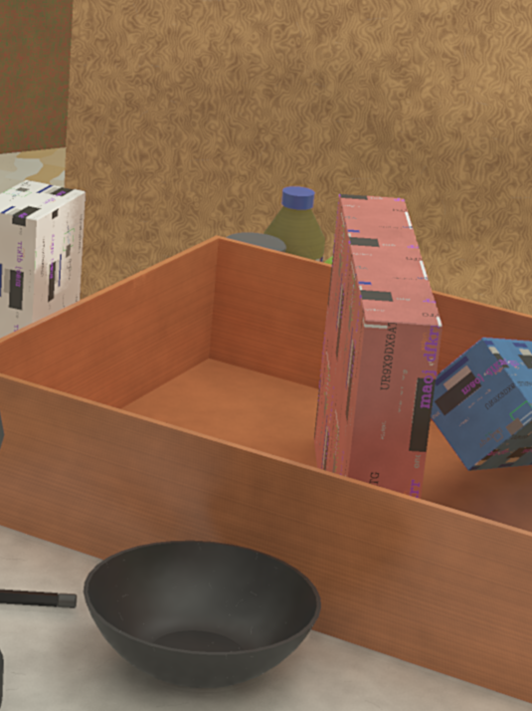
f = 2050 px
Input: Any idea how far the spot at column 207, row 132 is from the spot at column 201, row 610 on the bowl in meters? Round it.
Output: 0.8 meters
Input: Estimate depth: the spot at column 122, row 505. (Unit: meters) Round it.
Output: 1.5 meters
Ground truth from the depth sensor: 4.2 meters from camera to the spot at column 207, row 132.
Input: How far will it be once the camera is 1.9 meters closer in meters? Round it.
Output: 2.3 meters
